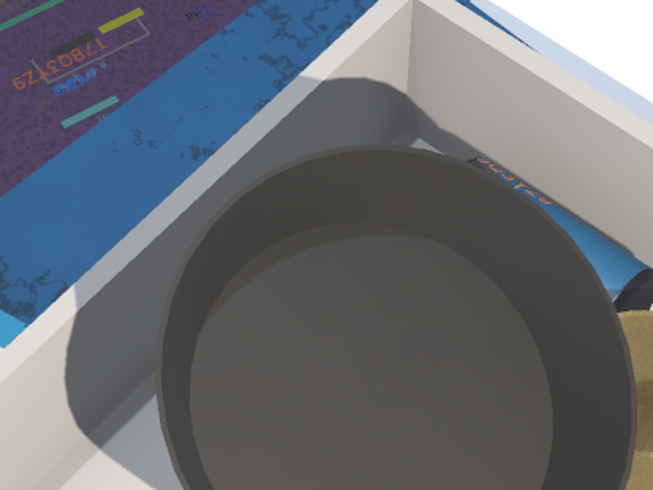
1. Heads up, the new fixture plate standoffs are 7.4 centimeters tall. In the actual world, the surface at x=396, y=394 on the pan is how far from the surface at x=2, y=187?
127.7 centimeters
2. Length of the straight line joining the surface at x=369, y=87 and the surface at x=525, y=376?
21.6 centimeters
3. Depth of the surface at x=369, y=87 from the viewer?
138.4 centimeters
